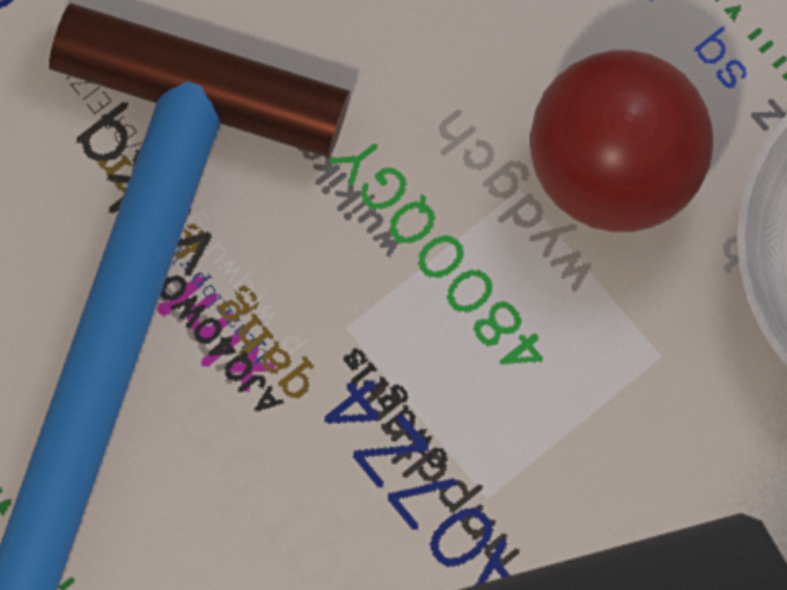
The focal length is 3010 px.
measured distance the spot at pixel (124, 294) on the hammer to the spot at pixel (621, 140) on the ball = 0.188 metres
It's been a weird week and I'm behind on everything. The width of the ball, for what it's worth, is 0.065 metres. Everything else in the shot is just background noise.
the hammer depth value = 1.089 metres
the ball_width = 0.065 metres
